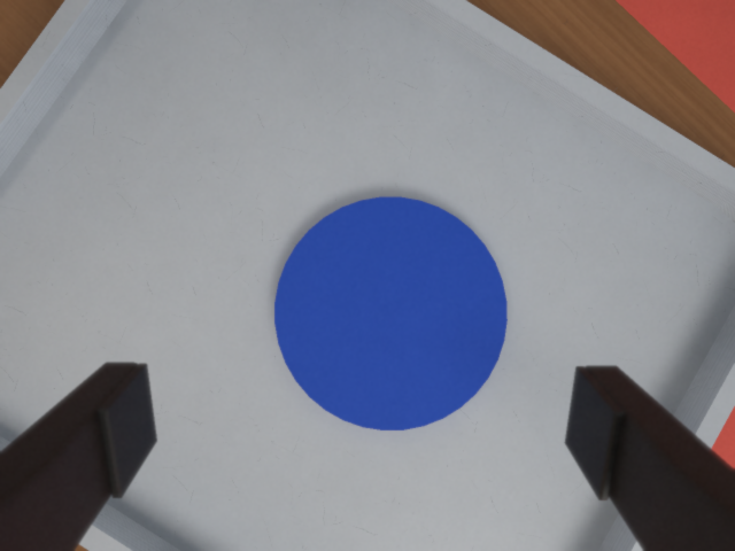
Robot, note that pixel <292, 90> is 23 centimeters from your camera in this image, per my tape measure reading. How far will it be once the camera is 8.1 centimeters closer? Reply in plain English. That would be 14.9 centimeters.
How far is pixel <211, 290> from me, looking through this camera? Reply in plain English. That's 22.2 centimeters.
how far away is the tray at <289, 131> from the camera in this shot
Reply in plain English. That's 22.9 centimeters.
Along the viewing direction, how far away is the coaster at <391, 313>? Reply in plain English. 22 centimeters.
